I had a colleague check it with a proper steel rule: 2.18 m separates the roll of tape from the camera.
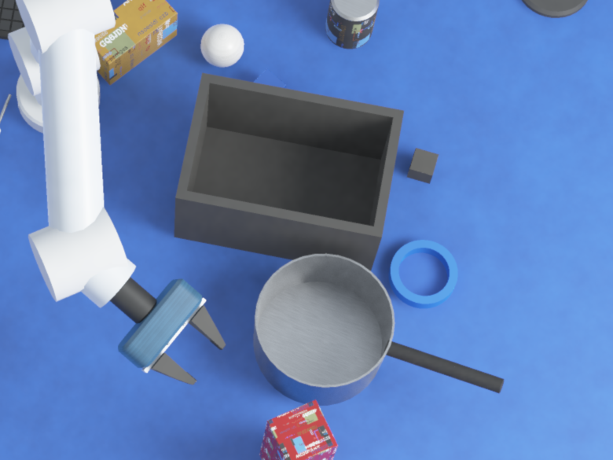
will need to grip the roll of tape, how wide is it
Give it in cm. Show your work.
Depth = 218.0 cm (as stated)
Endpoints: (392, 262), (454, 286)
Size in pixels = √((454 − 392)² + (286 − 262)²) = 66 px
Focal length ≈ 2040 px
Physical size = depth × size in pixels ÷ focal length = 218.0 × 66 ÷ 2040 = 7.1 cm
